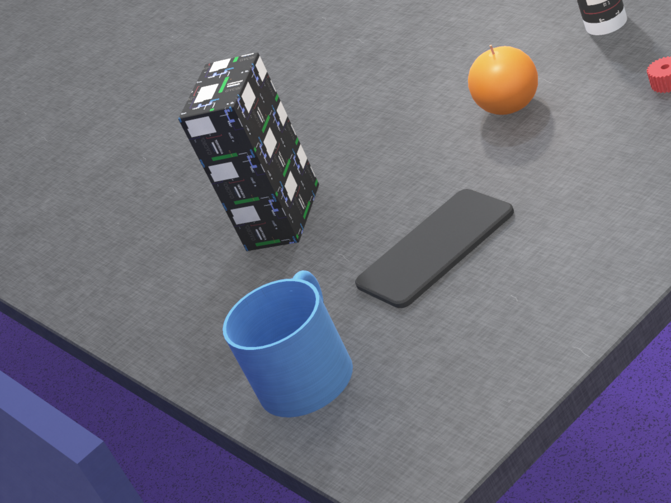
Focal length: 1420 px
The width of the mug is 85 mm.
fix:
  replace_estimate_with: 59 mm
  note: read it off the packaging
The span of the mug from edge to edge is 59 mm.
